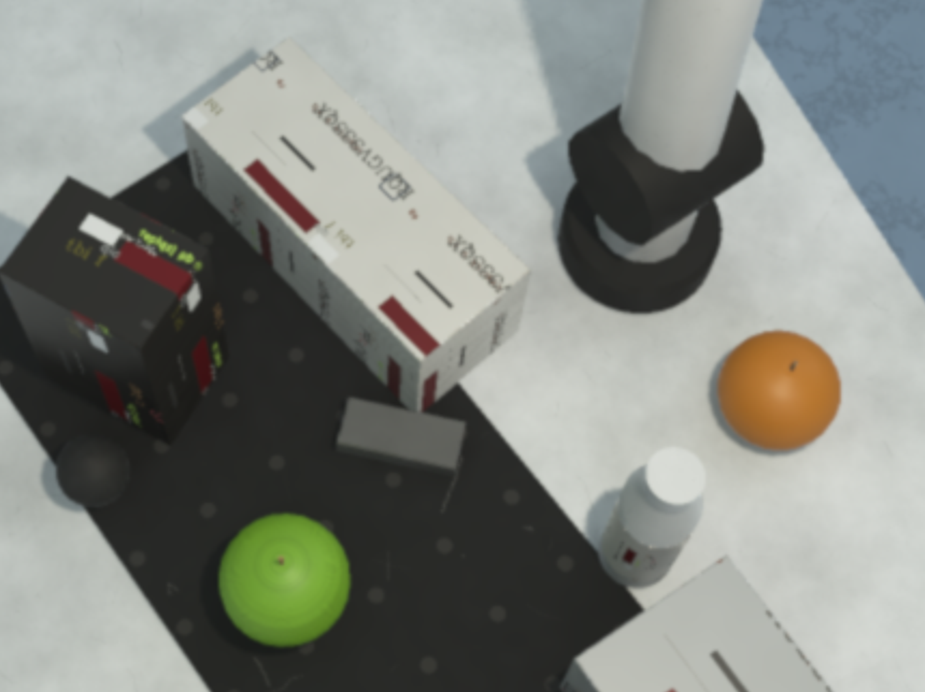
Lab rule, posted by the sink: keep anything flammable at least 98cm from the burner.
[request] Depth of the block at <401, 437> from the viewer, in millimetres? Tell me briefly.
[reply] The camera is separated from the block at <401, 437> by 983 mm.
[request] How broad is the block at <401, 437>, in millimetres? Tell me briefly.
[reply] The span of the block at <401, 437> from edge to edge is 32 mm.
